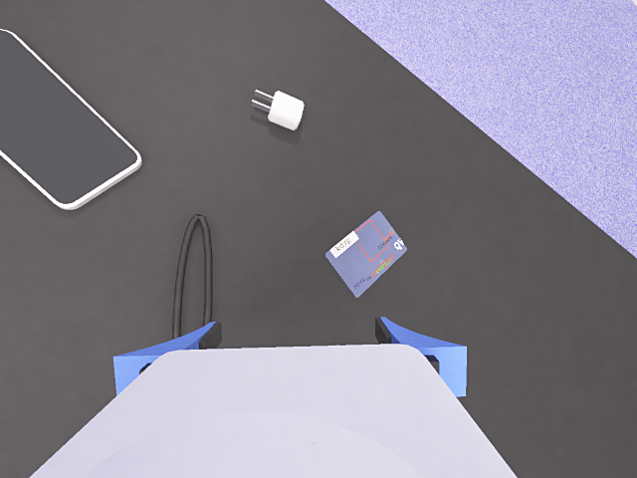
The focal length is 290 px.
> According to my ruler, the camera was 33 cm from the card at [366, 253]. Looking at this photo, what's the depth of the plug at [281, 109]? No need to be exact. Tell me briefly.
That's 31 cm.
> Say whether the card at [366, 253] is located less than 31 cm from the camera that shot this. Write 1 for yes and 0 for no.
0
